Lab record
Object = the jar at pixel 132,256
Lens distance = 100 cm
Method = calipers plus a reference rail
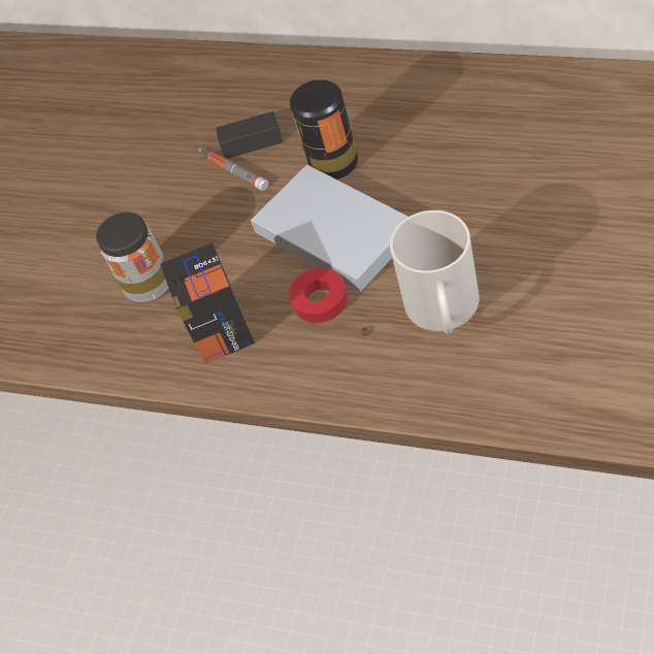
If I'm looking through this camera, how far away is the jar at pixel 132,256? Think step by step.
Depth ~ 100.0 cm (from the question)
There's nothing to calculate: the depth is 100.0 cm.
